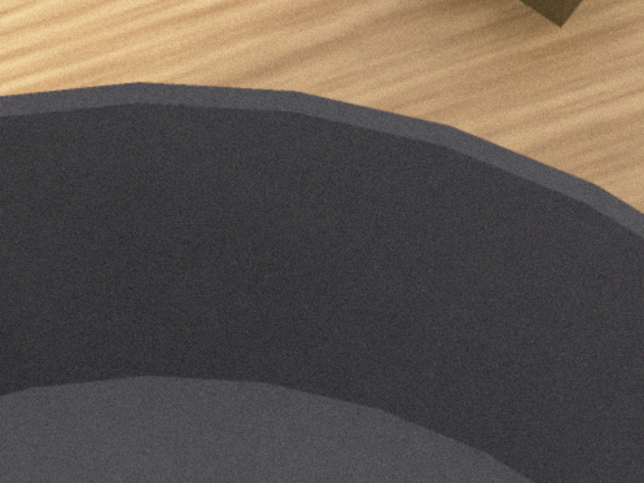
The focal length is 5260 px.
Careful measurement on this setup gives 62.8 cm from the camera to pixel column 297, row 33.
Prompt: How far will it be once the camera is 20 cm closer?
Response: 42.8 cm

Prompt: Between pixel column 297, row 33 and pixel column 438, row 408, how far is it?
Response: about 5.3 cm

